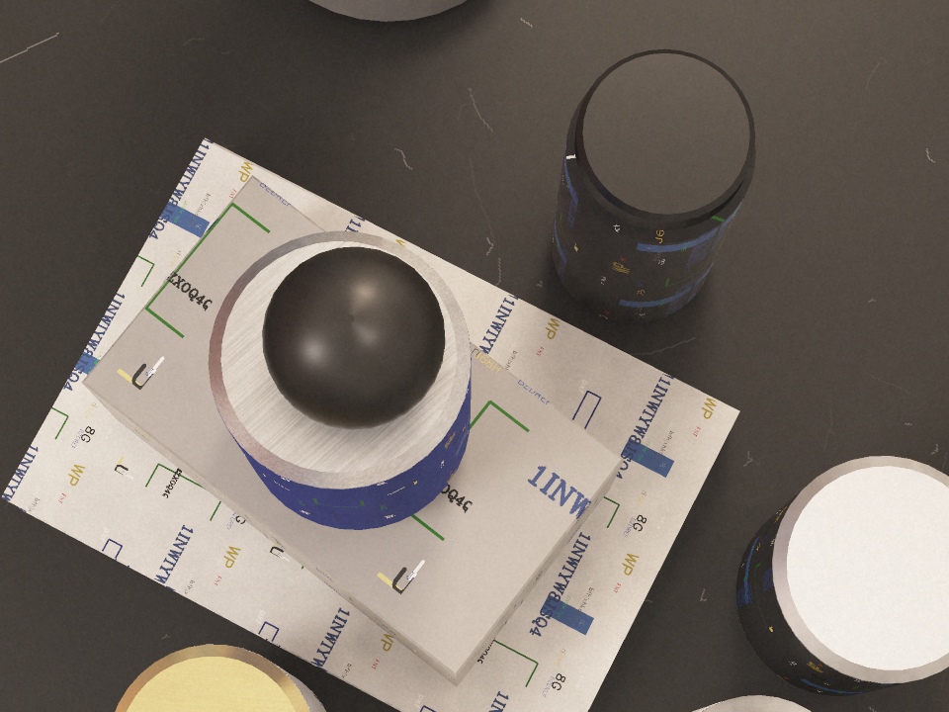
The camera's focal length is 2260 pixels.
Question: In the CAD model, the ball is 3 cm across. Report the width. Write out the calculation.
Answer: Physical size ≈ 3.0 cm (your figure)
So the width is 3.0 cm.
